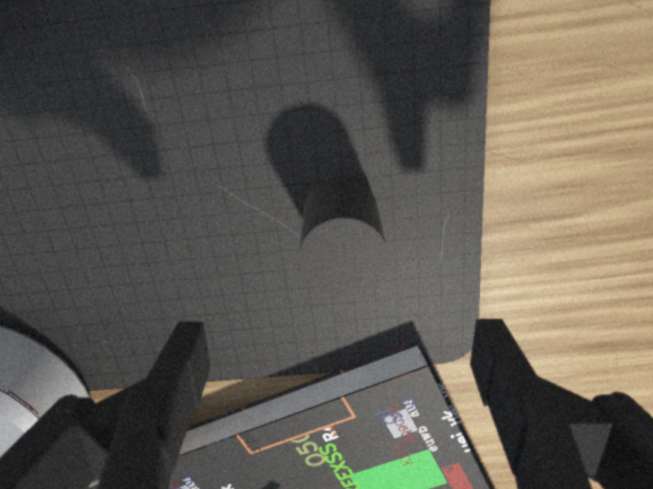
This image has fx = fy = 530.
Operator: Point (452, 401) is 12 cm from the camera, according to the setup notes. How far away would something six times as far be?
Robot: 72 cm
